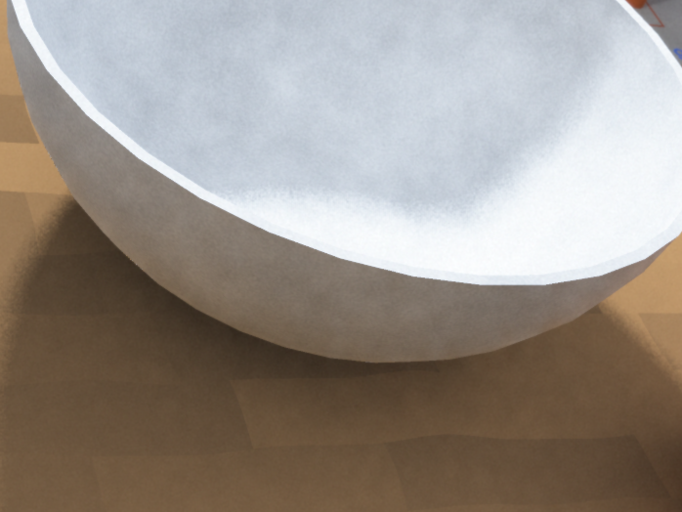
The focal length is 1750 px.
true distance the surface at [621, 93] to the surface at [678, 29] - 161.1 cm
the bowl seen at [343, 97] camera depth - 49.5 cm
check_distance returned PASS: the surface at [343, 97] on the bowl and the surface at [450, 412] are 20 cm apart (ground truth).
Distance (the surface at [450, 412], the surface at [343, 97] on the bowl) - 20 cm
